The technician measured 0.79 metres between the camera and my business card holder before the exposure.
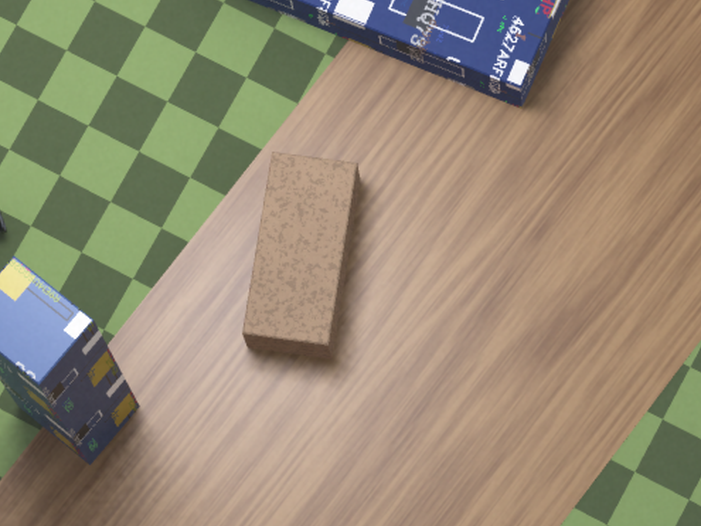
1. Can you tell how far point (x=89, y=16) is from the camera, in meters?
1.95 metres
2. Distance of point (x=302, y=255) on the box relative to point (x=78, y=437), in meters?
0.15 metres
